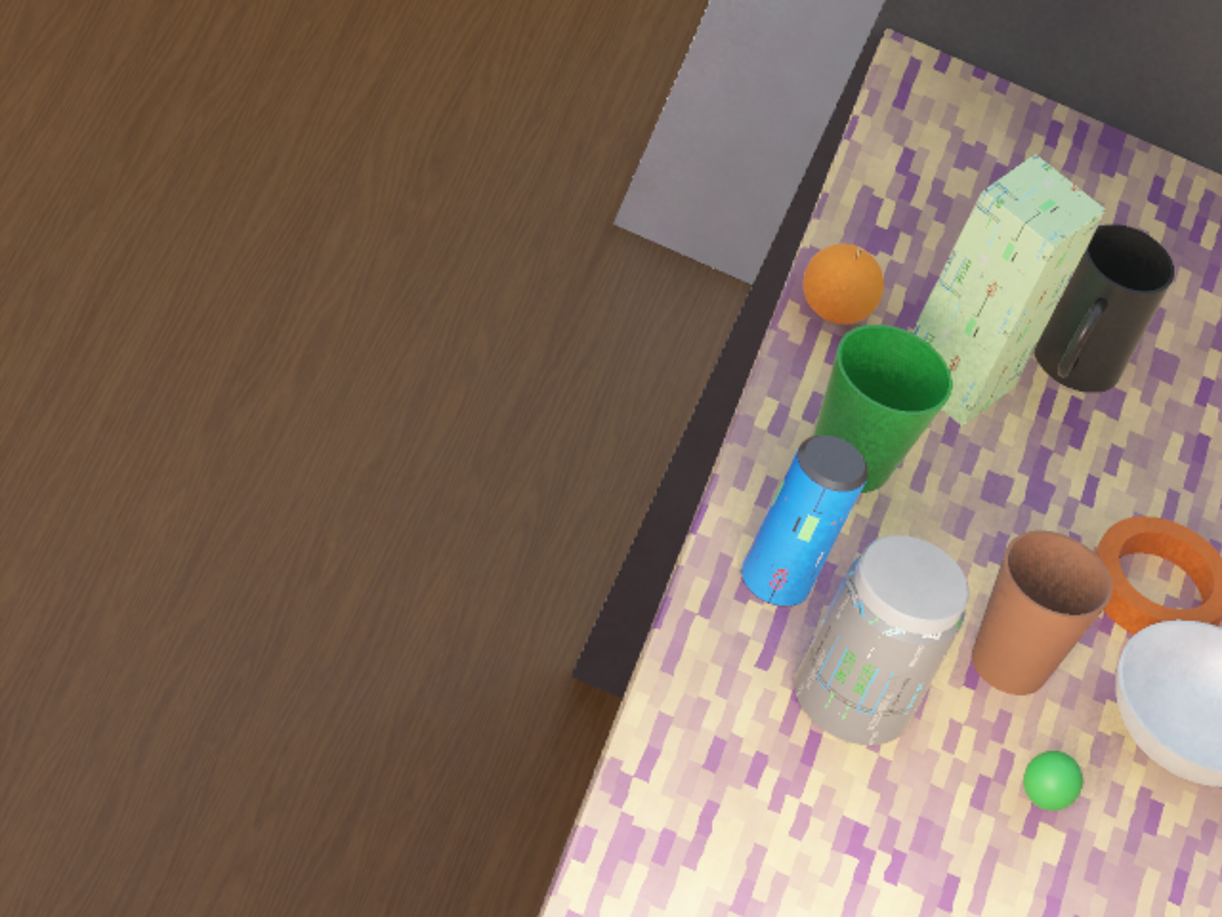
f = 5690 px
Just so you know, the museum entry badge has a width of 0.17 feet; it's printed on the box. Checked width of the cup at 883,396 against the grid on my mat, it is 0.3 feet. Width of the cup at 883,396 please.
0.3 feet.
